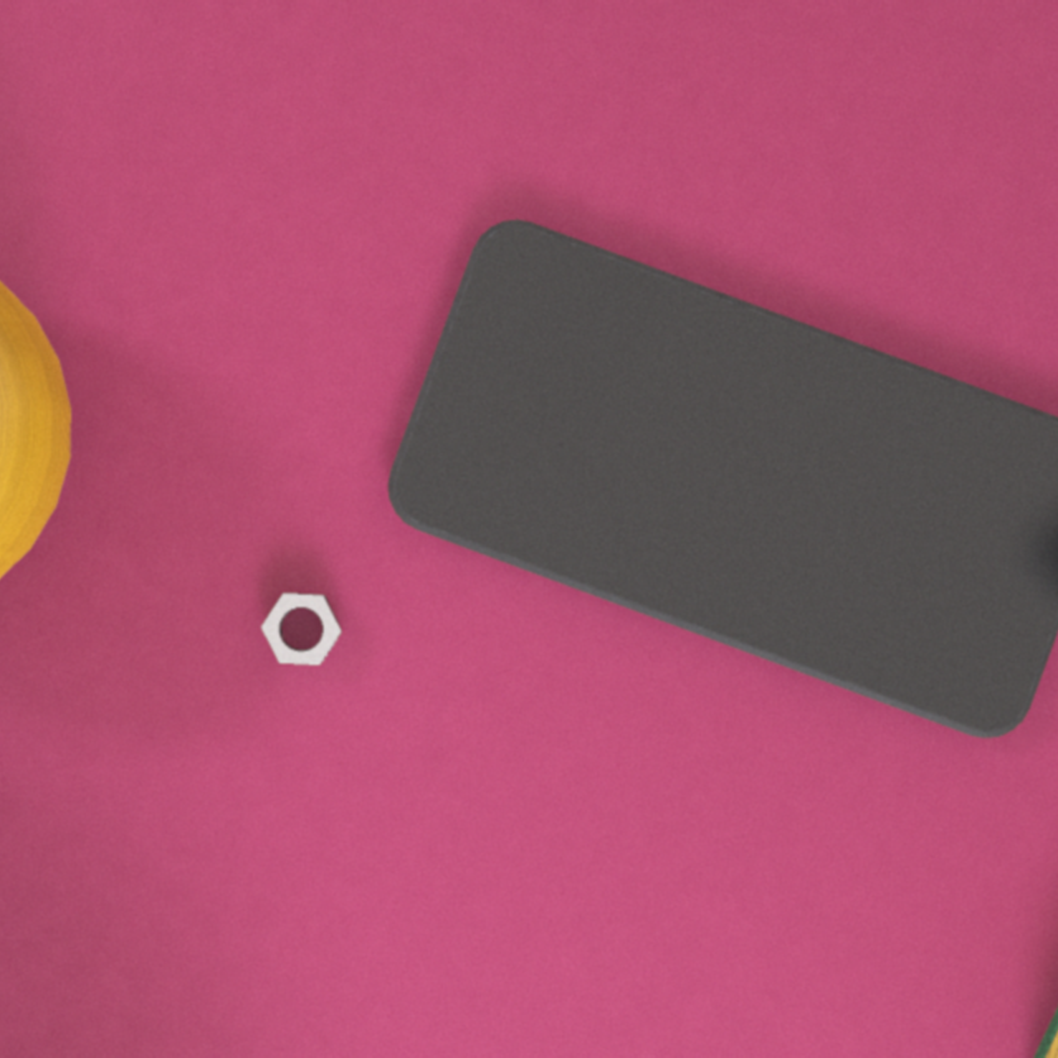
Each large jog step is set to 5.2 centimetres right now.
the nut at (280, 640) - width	1.8 centimetres
